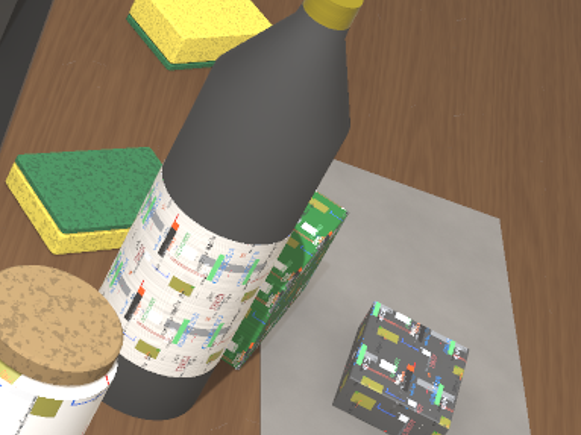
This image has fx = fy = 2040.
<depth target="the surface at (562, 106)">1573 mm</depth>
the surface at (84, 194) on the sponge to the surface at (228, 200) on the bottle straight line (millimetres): 200
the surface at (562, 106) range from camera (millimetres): 1573
